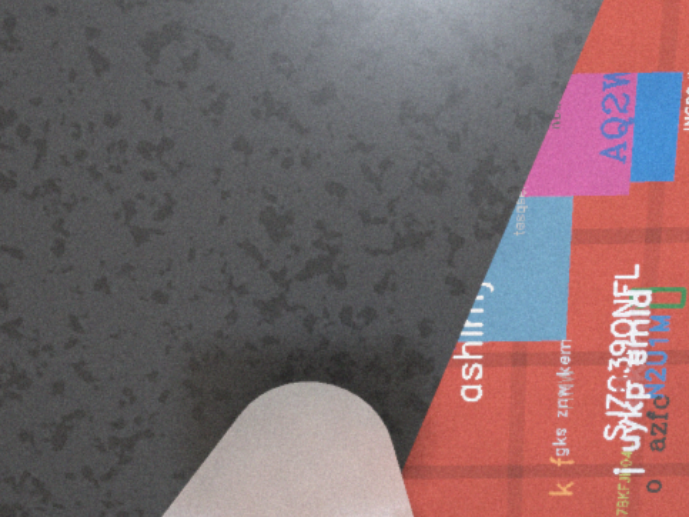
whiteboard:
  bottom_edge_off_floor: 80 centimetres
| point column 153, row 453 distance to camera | 23 centimetres |
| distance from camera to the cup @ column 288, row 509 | 13 centimetres |
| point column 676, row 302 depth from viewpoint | 21 centimetres |
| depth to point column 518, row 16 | 19 centimetres |
